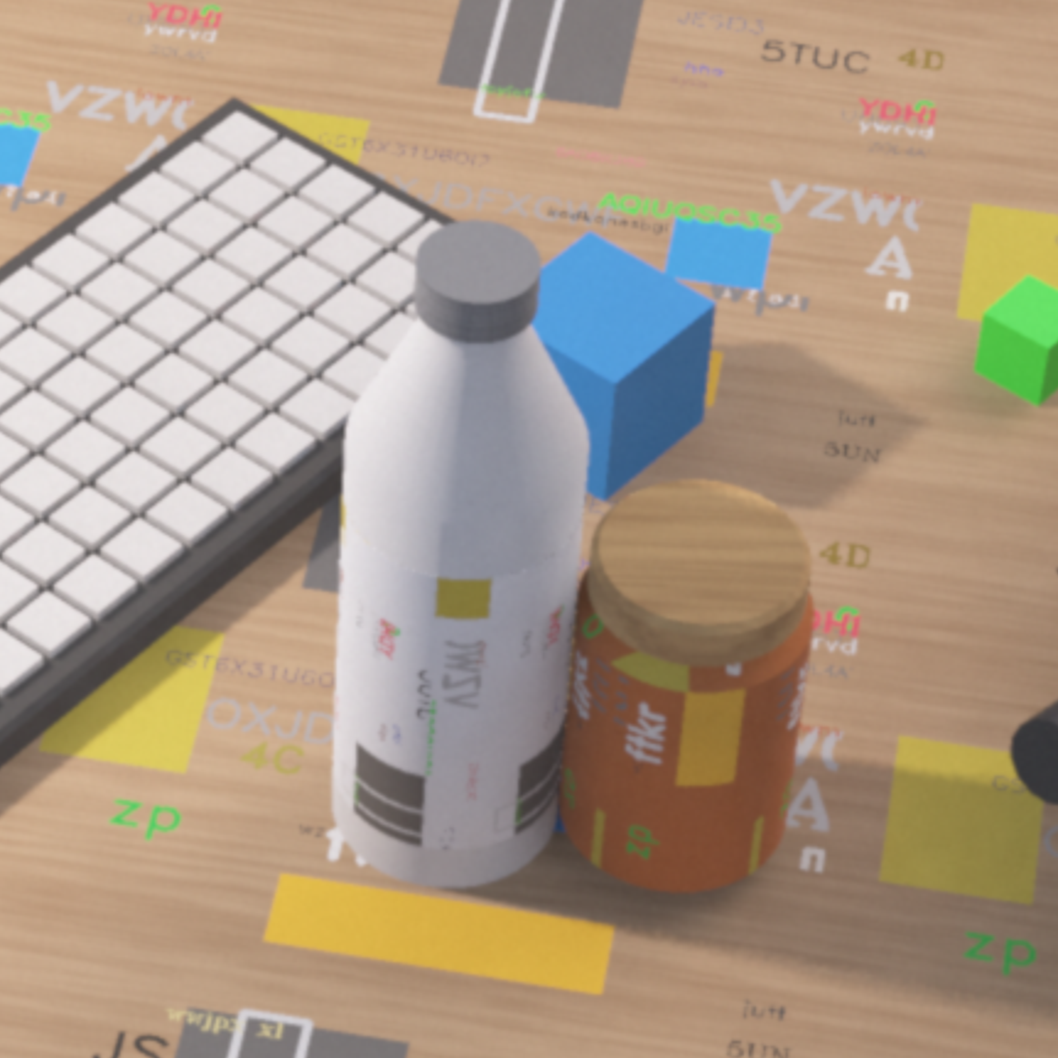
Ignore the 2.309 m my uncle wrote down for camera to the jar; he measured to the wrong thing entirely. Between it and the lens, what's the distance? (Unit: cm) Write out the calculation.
Actual size ~ 11.0 cm
Edges: (660, 890), (711, 481)
Size in the image = sqrt((711 - 660)**2 + (890 - 481)**2) = 412 px
Focal length ~ 4730 px
Distance = focal length * actual size / size in the image = 4730 * 11.0 / 412 = 126.3 cm
